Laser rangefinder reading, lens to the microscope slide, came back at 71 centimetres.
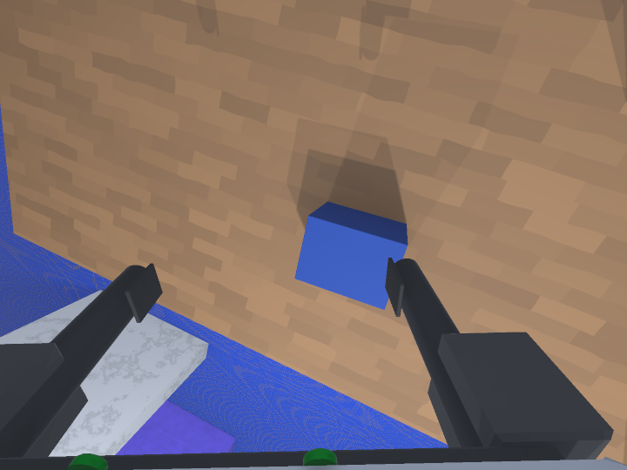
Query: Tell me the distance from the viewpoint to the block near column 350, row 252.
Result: It's about 20.1 centimetres away.
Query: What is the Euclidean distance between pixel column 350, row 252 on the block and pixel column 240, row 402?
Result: It comes to 175.9 centimetres.
